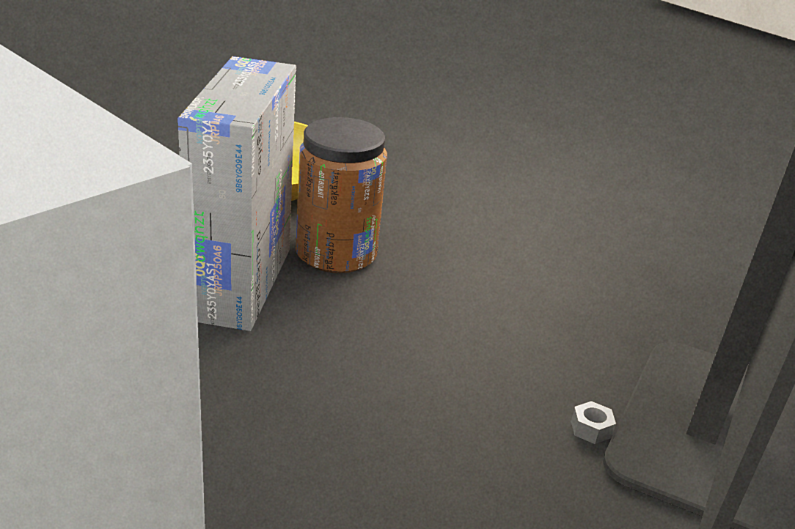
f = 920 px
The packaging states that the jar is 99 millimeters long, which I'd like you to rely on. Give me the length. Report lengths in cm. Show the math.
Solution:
Physical span ≈ 9.9 cm (your figure)
So the length is 9.9 cm.
